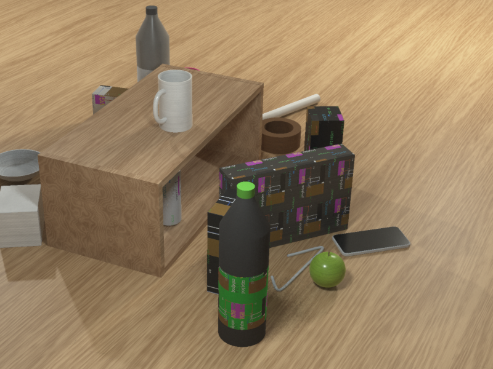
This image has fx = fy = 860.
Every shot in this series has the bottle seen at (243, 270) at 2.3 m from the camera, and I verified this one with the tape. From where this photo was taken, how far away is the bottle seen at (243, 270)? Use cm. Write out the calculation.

Depth = 230.0 cm (as stated)
There's nothing to calculate: the depth is 230.0 cm.
